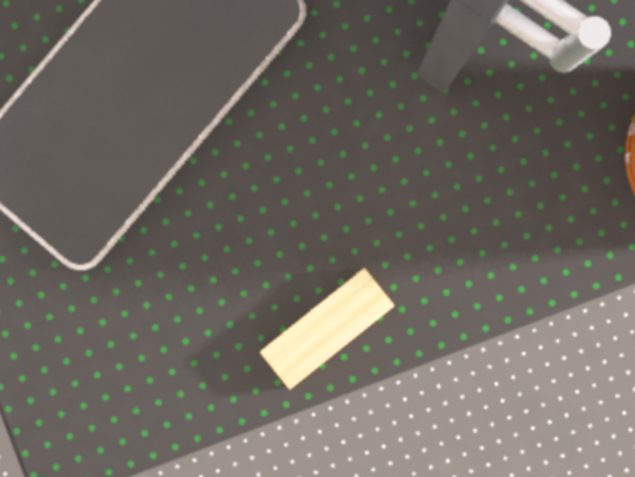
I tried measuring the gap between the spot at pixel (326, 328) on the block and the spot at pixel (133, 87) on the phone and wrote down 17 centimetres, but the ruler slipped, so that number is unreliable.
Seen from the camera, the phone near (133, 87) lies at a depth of 137 centimetres.
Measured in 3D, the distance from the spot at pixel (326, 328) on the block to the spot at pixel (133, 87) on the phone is 13 centimetres.
